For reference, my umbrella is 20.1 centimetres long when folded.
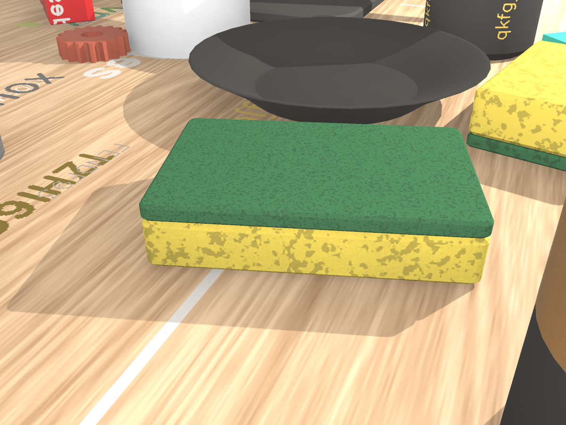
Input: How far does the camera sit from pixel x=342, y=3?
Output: 48.3 centimetres
